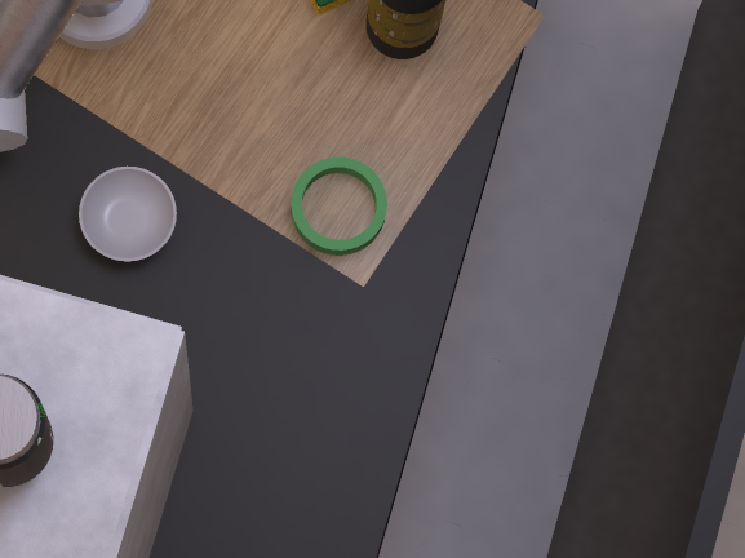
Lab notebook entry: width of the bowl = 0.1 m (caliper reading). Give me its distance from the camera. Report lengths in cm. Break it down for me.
Real span = 10.0 cm (your figure)
Edges: (79, 213), (176, 213)
Span in pixels = 176 - 79 = 97 px
Focal length: about 2660 px
Depth = focal length * real span / span in pixels = 2660 * 10.0 / 97 = 274.2 cm
